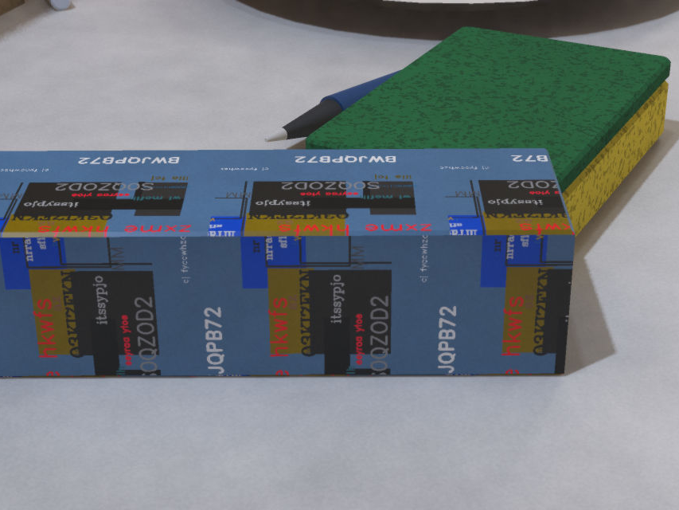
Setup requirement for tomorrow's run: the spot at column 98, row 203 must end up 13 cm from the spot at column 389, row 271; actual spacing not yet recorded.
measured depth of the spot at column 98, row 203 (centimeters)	30
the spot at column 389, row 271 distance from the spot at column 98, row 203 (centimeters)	6.5
